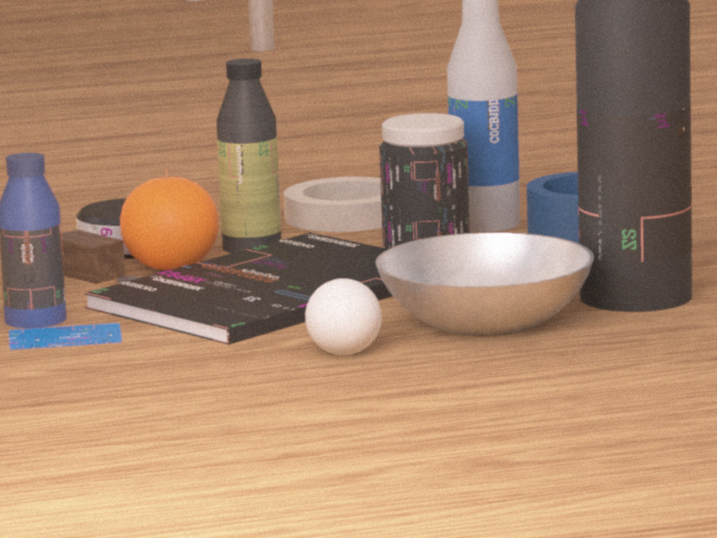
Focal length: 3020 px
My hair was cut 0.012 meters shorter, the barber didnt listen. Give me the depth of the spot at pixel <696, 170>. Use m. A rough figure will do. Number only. 2.8
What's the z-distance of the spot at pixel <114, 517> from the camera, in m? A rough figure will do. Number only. 1.9
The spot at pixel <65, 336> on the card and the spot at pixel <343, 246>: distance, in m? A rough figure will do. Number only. 0.3
